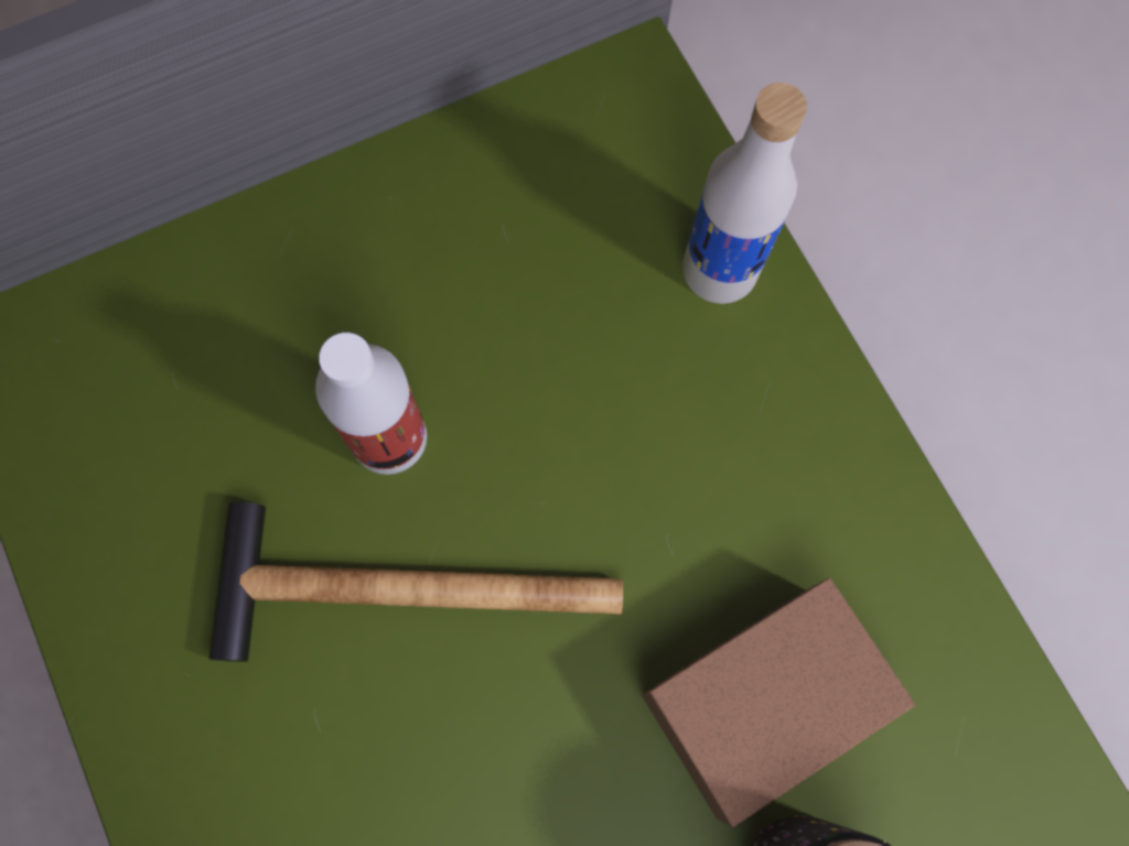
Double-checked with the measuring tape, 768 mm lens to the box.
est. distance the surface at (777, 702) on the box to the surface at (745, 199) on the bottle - 363 mm
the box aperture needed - 108 mm
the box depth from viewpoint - 768 mm
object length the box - 164 mm
